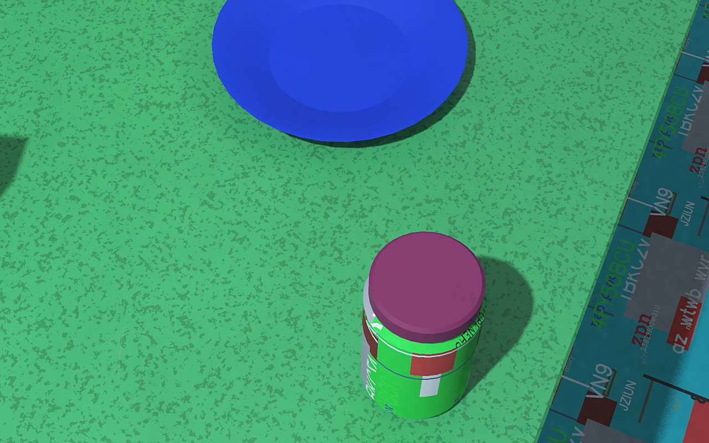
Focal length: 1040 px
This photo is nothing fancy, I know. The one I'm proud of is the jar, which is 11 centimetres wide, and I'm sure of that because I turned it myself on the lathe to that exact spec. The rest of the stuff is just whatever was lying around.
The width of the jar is 11 centimetres.
